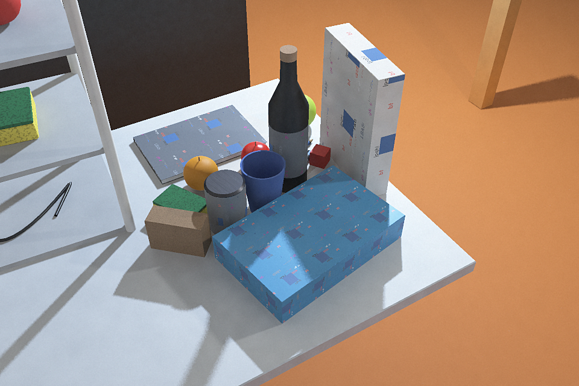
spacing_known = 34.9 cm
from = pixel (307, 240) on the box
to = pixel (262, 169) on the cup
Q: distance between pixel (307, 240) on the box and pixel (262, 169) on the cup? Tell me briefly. I get 34.9 cm.
